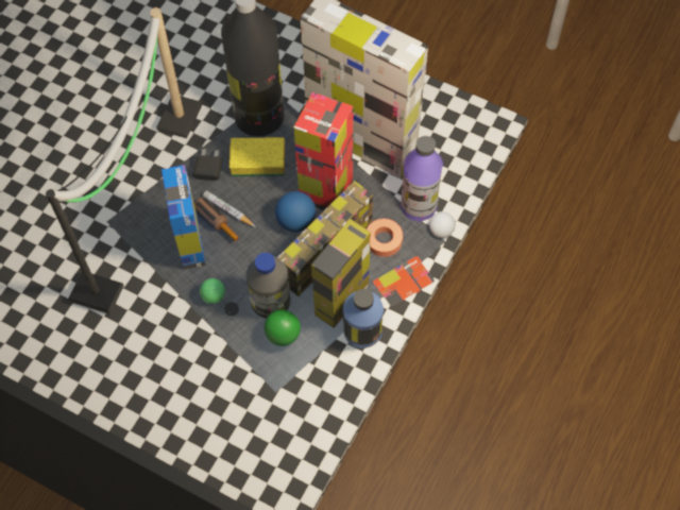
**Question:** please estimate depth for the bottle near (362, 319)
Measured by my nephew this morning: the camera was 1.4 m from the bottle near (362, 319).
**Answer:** 1.4 m.

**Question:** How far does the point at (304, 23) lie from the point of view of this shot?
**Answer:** Roughly 1.4 m.

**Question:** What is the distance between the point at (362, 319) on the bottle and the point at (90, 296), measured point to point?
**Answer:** Roughly 0.37 m.

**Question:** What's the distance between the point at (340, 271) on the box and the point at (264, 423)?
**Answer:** Roughly 0.22 m.

